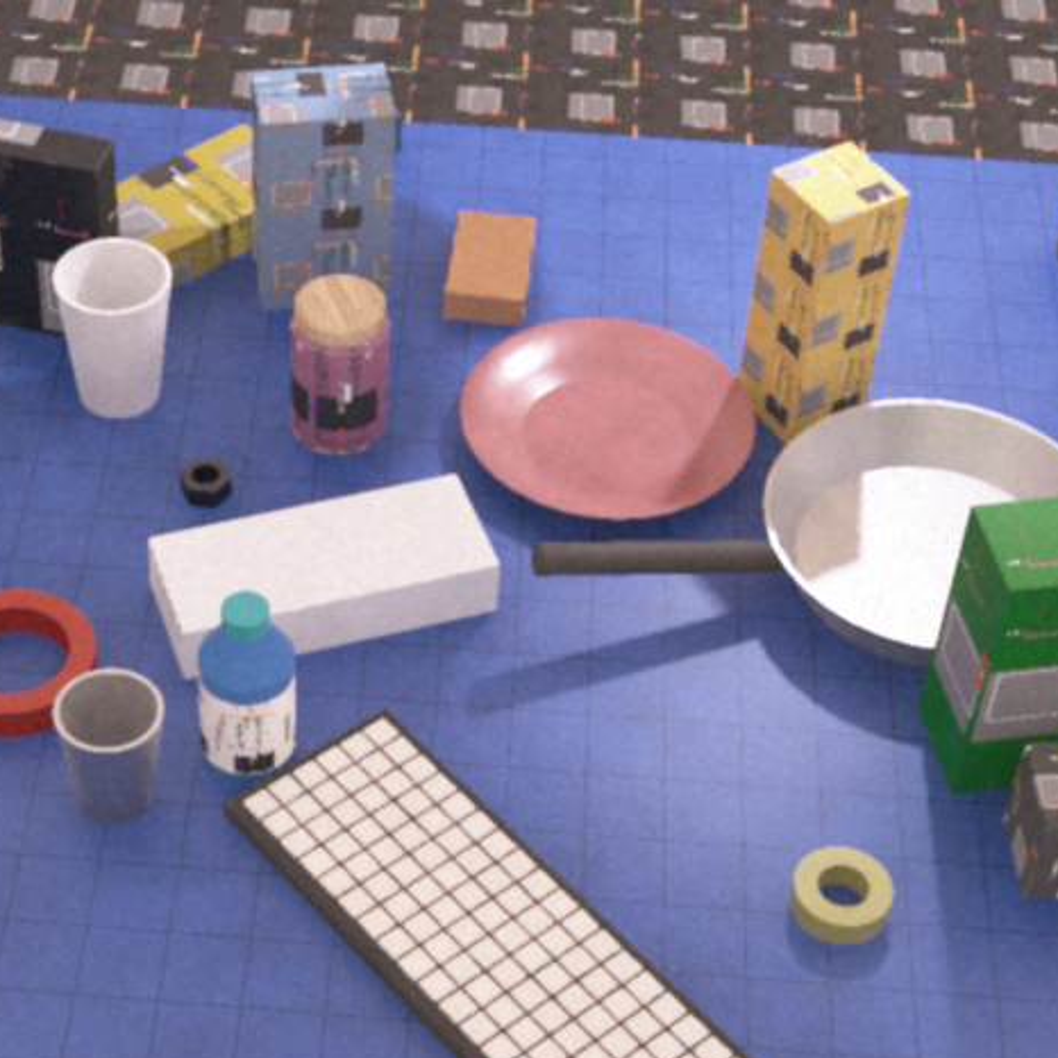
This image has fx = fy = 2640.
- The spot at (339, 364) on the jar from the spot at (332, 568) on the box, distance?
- Approximately 16 cm
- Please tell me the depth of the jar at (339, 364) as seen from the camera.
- Approximately 182 cm
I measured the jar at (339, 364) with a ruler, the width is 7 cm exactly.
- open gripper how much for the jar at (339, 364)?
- 7 cm
